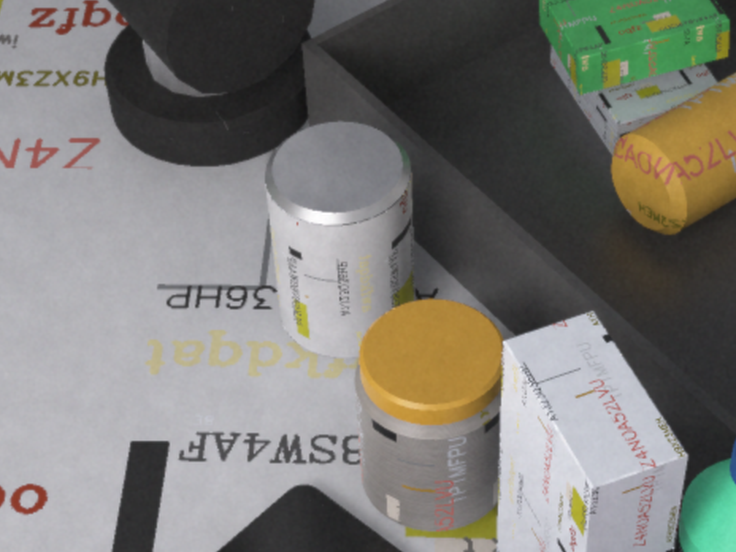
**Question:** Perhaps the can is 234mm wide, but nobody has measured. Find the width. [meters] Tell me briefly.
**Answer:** 0.071 meters, roughly.

